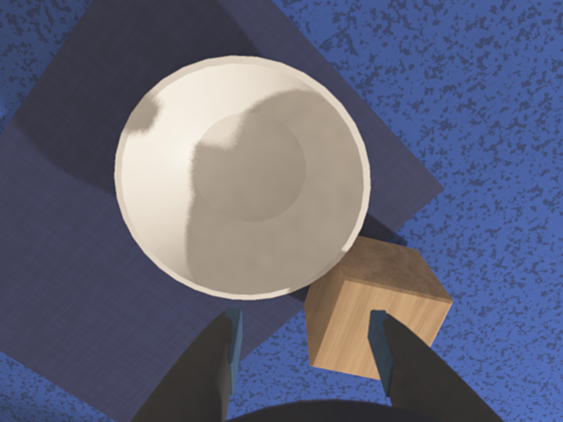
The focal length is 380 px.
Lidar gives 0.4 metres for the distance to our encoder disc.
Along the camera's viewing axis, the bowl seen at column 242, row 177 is 0.212 metres out.
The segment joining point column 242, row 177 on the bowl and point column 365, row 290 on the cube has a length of 0.09 metres.
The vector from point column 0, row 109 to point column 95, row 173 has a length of 0.058 metres.
